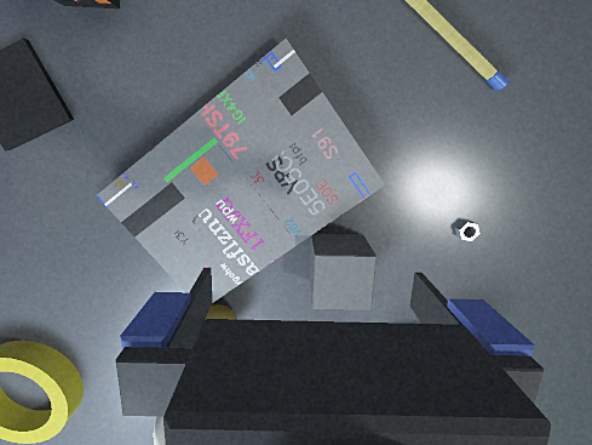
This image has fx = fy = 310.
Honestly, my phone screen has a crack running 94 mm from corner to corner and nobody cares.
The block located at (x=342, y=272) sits 243 mm from the camera.
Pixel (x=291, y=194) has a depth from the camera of 251 mm.
